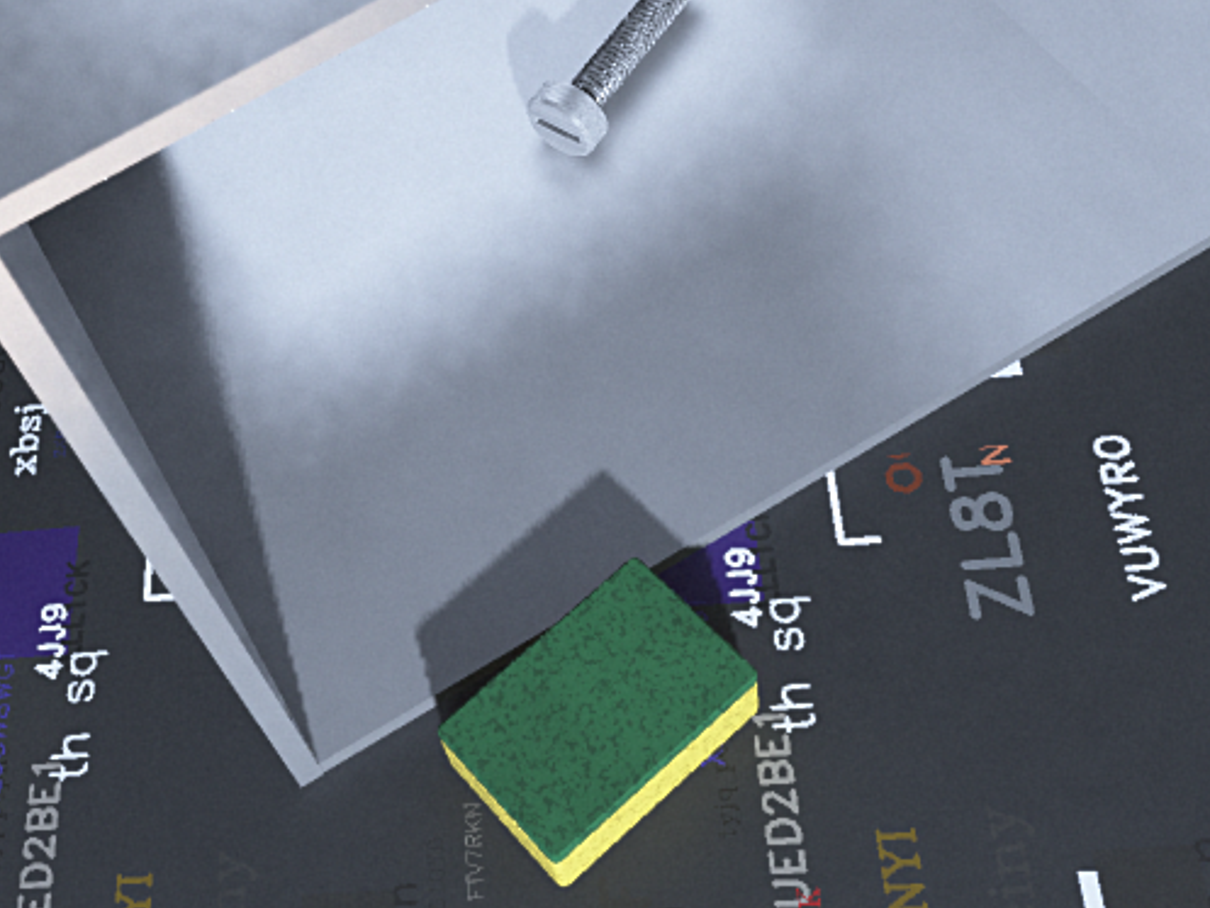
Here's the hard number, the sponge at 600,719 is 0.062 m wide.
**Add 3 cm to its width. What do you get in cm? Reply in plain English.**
That comes to 9.2 cm.

